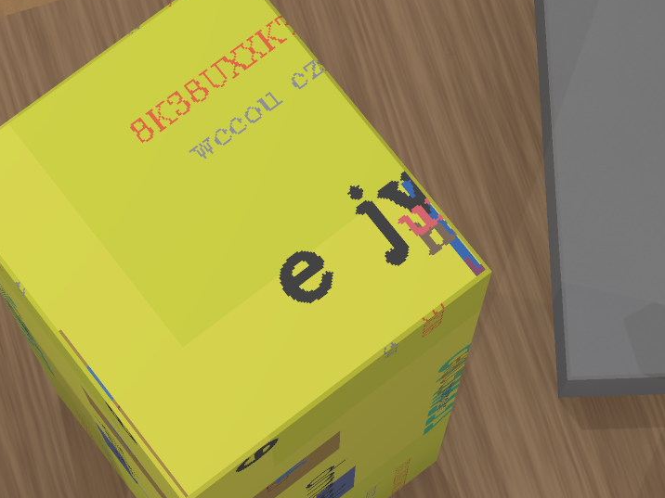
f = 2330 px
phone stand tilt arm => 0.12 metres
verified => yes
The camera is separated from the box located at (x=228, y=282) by 0.4 metres.
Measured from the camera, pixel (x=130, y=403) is 0.39 metres away.
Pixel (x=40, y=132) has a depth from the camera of 0.41 metres.
